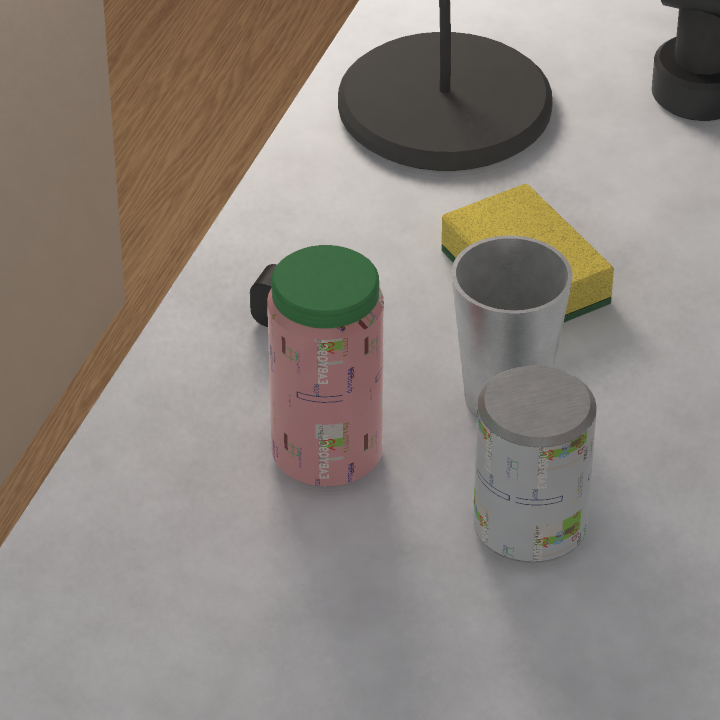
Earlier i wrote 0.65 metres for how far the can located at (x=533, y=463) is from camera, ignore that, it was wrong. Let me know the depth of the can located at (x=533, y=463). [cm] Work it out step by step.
True span: about 12.6 cm
Edge pixels: (526, 561), (539, 366)
Span in pixels = sqrt((539 - 526)^2 + (561 - 366)^2) = 195 px
Focal length: about 2810 px
Distance from the camera = focal length * true span / span in pixels = 2810 * 12.6 / 195 = 181.6 cm
